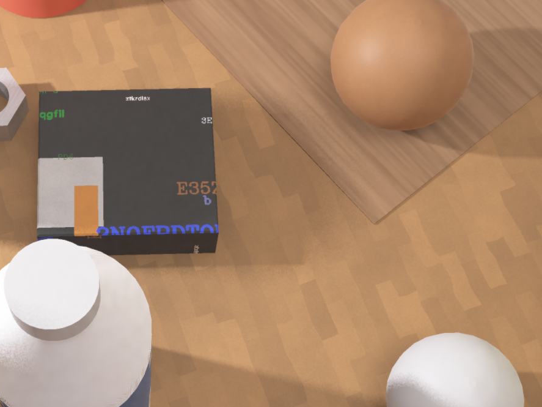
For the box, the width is 82mm.
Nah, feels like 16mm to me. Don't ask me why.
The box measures 82mm across.
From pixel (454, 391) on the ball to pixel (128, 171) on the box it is 174mm.
